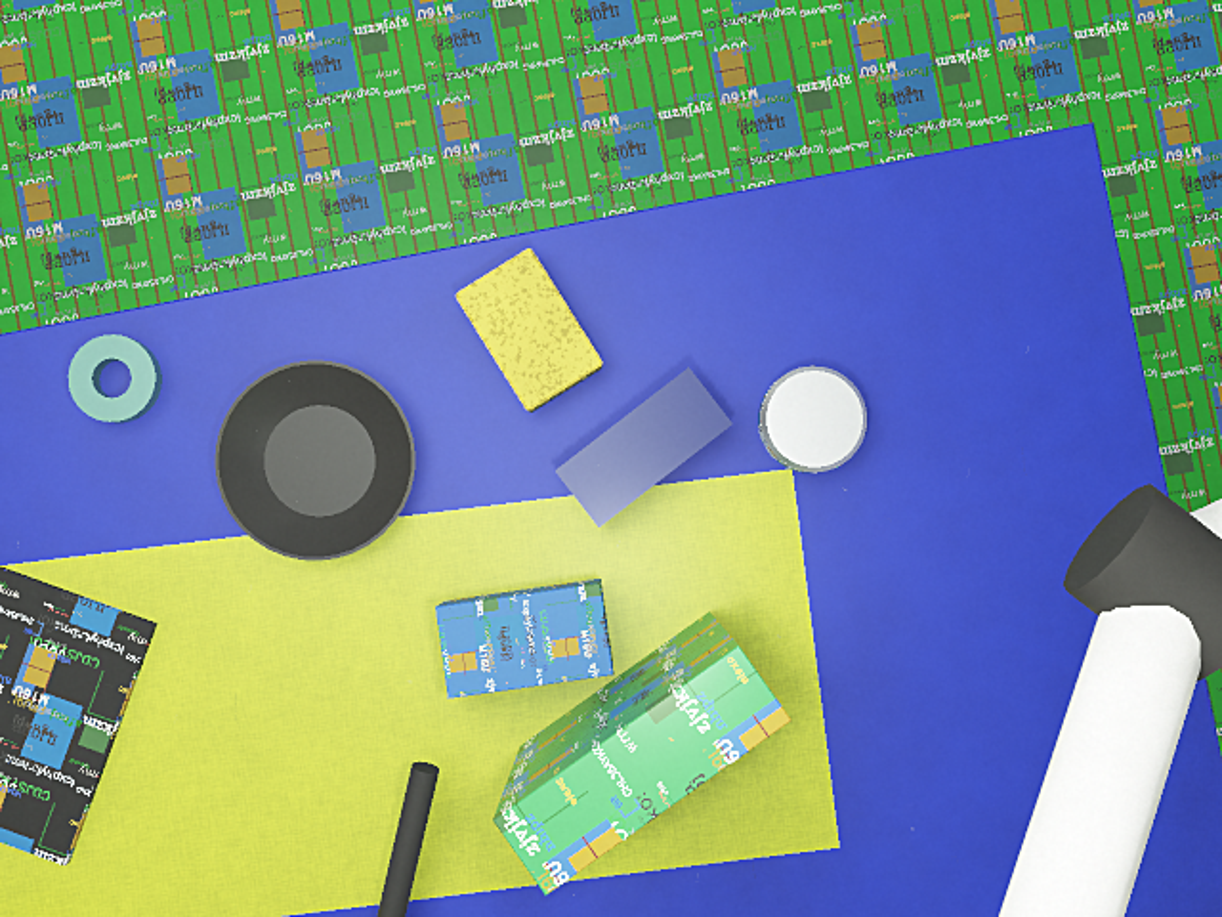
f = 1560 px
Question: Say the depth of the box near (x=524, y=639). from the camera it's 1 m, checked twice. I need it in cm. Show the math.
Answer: Depth ~ 100.0 cm (given)
No estimate is needed, so the answer is 100.0 cm.
